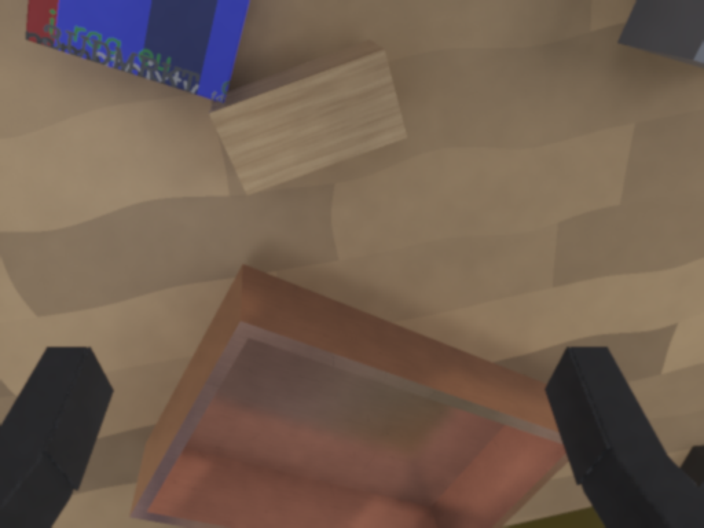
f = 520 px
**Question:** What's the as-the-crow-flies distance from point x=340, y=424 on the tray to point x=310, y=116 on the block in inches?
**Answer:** 7.8 inches

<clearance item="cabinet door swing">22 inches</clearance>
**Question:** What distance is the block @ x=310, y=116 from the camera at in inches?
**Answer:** 7.8 inches

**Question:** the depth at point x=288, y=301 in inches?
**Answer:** 9.8 inches

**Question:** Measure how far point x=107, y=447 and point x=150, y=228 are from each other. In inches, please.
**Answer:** 5.8 inches

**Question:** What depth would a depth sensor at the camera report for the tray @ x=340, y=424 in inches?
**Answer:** 12.6 inches

